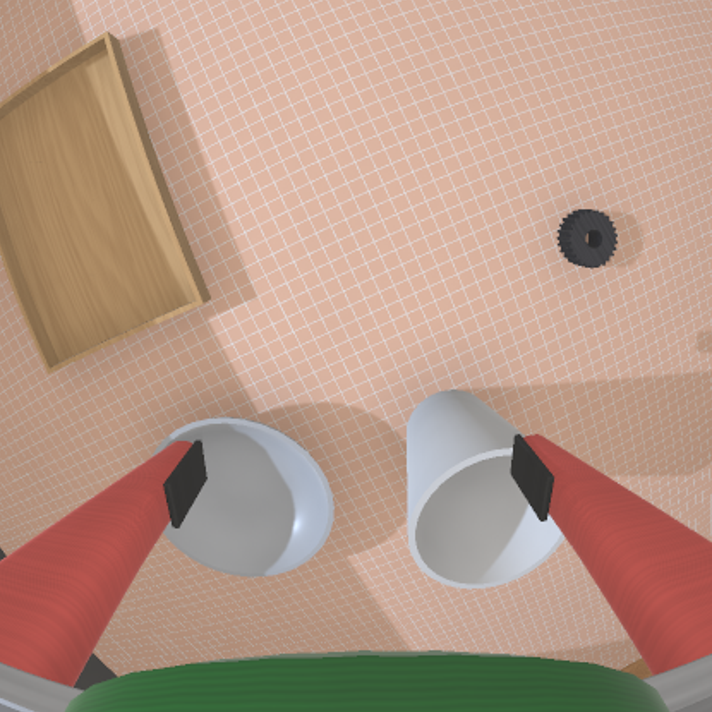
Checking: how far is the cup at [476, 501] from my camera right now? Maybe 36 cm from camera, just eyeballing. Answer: 23.5 cm.
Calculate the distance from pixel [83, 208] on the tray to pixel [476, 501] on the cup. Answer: 26.7 cm.
